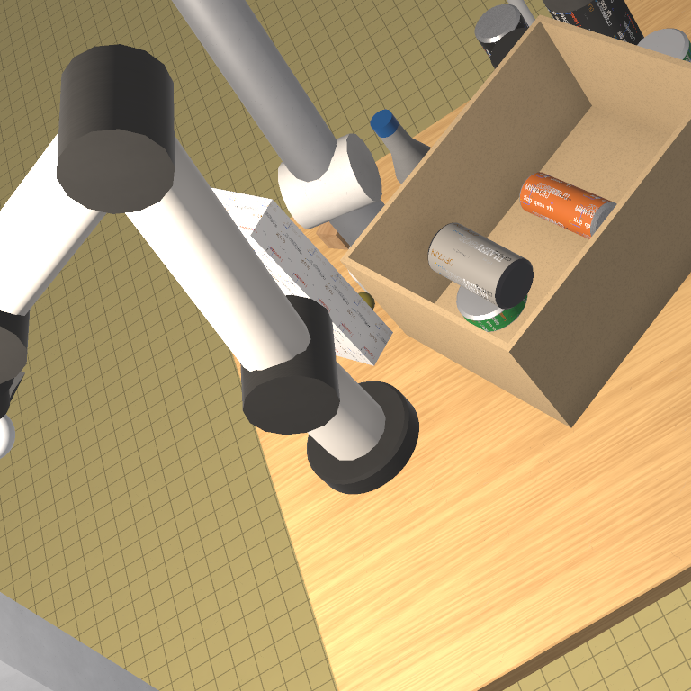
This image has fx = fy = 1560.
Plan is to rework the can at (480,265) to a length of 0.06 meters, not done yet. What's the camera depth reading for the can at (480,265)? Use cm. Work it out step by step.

Real span ≈ 13.3 cm
Edge pixels: (431, 240), (528, 291)
Span in pixels = sqrt((528 - 431)^2 + (291 - 240)^2) = 110 px
Distance = focal length * real span / span in pixels = 1560 * 13.3 / 110 = 188.6 cm
